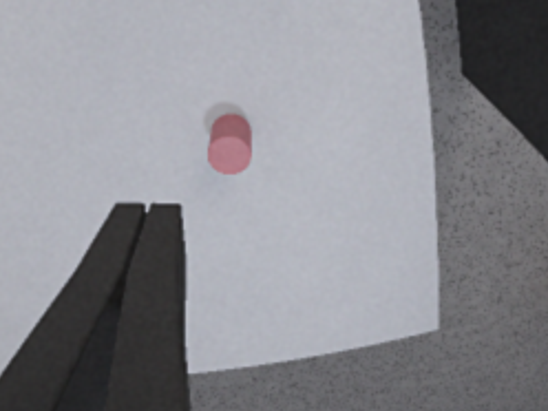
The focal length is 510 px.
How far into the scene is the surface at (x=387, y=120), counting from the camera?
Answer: 18.1 in
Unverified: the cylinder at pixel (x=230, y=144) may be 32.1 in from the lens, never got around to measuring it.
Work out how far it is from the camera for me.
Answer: 16.4 in
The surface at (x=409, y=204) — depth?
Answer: 20.3 in
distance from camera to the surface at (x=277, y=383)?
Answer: 77.2 in
